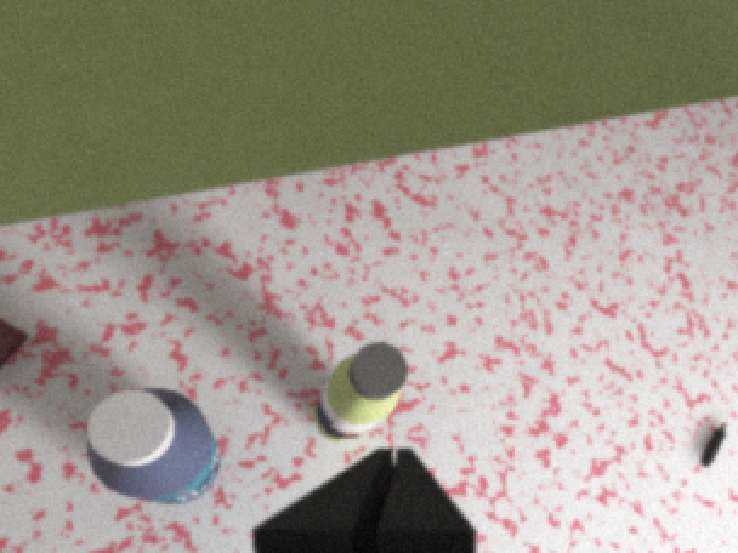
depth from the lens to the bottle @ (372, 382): 272 millimeters
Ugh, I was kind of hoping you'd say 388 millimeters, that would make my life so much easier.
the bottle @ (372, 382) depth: 272 millimeters
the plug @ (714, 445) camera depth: 437 millimeters
